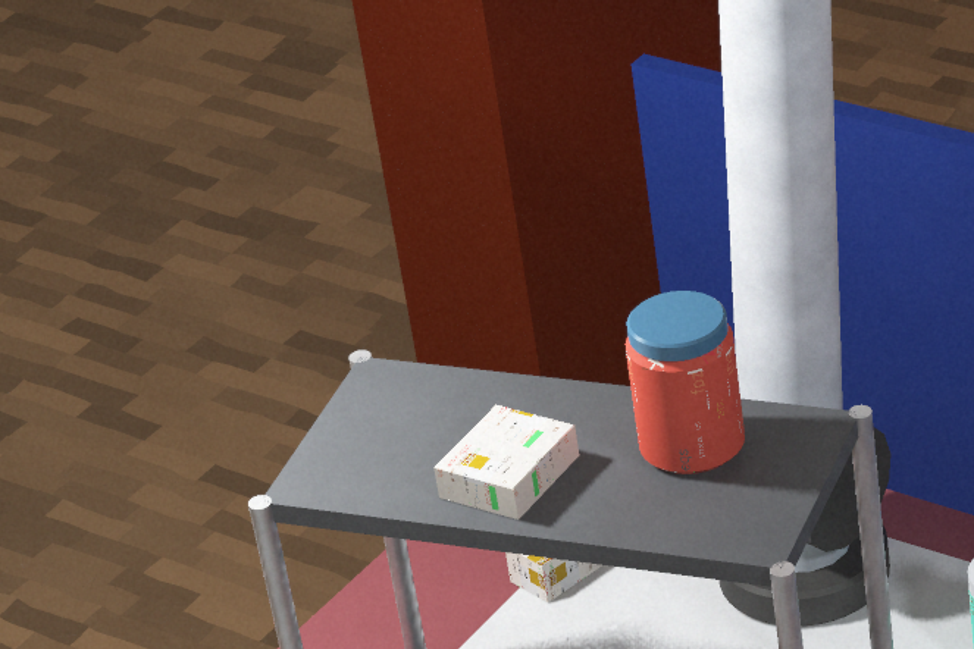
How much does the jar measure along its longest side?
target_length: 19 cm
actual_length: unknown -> Around 13 cm.
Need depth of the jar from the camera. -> Around 250 cm.
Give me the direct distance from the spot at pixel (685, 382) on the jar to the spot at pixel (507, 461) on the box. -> Around 14 cm.
